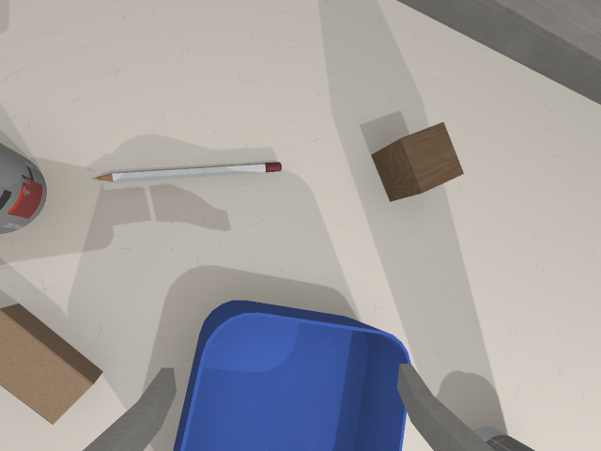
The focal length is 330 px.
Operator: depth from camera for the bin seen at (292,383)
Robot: about 10 inches
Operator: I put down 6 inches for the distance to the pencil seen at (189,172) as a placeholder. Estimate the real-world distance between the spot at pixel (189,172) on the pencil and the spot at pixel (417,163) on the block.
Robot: about 7 inches
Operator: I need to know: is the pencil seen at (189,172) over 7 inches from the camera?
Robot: yes
